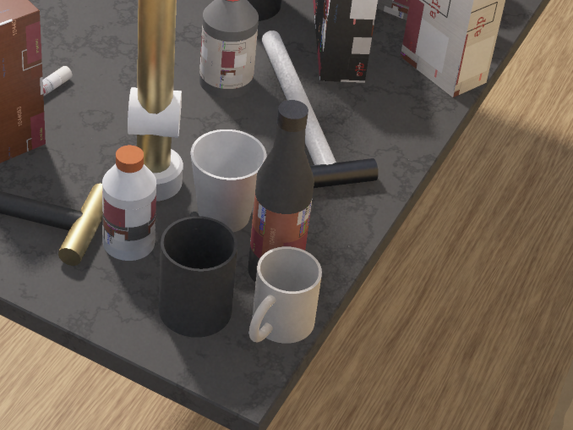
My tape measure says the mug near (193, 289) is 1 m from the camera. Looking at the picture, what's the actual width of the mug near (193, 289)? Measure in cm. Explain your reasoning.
Distance = 100.0 cm, as given
Endpoints: (160, 273), (234, 276)
Apparent size = √((234 - 160)² + (276 - 273)²) = 74 px
Focal length ≈ 1330 px
True size = distance × apparent size / focal length = 100.0 × 74 / 1330 = 5.6 cm
